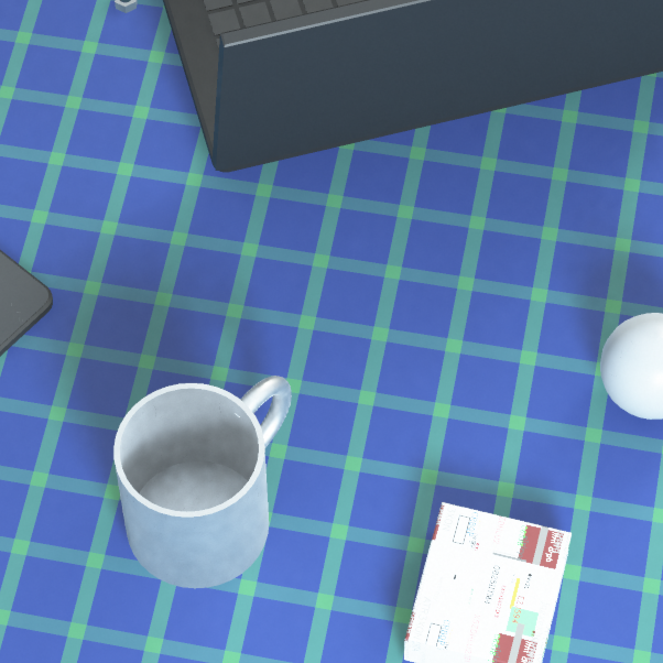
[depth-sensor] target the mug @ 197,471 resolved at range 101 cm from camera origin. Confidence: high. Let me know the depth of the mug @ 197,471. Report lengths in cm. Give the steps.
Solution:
Distance from the camera ≈ 101.0 cm, as given
So the depth is 101.0 cm.
